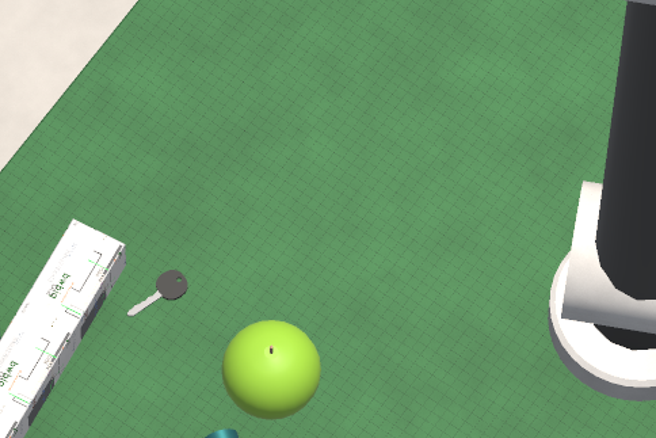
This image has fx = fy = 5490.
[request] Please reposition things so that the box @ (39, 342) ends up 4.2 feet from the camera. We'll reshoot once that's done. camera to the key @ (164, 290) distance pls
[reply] 13.5 feet
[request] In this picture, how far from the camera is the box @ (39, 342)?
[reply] 13.3 feet
